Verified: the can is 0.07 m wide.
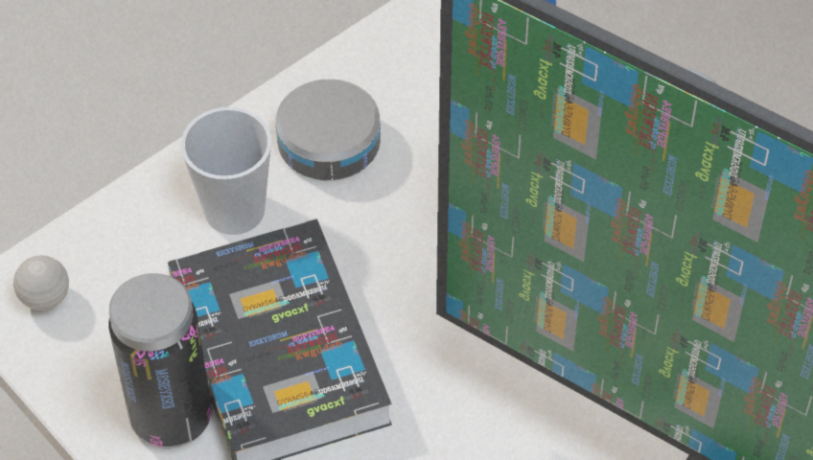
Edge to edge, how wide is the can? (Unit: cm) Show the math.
Actual size ≈ 7.0 cm (from the question)
So the width is 7.0 cm.
